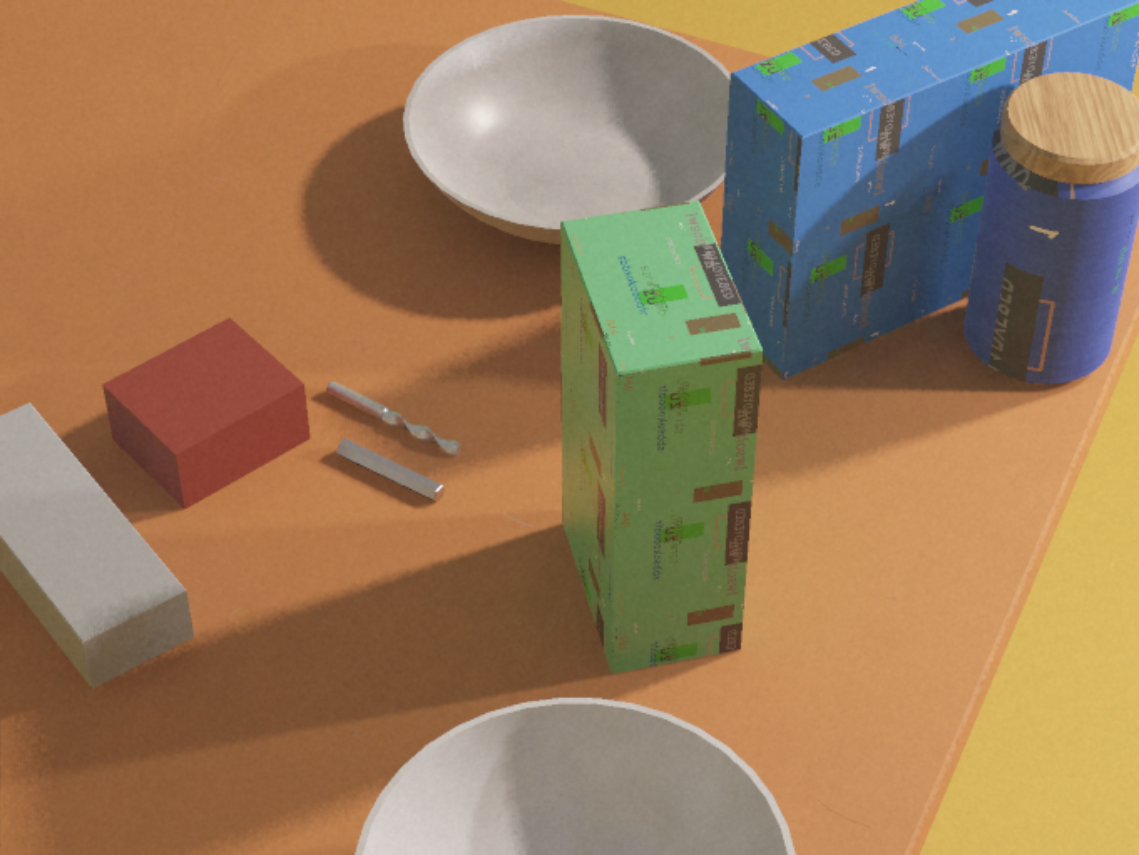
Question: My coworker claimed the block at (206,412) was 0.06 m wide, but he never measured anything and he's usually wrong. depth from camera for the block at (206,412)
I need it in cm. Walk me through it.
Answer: Real span ≈ 8.4 cm
Edges: (129, 454), (285, 367)
Span in pixels = √((285 - 129)² + (454 - 367)²) = 179 px
Focal length ≈ 2490 px
Distance = focal length · real span / span in pixels = 2490 · 8.4 / 179 = 116.8 cm
